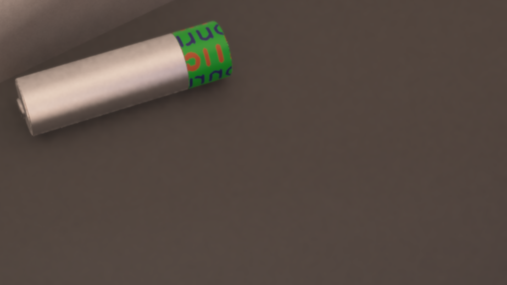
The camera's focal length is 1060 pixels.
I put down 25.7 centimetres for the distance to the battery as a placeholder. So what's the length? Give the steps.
Depth ≈ 32.2 cm
Endpoints: (18, 109), (228, 46)
Span in pixels = sqrt((228 - 18)^2 + (109 - 46)^2) = 219 px
Physical span = depth * span in pixels / focal length = 32.2 * 219 / 1060 = 6.7 cm
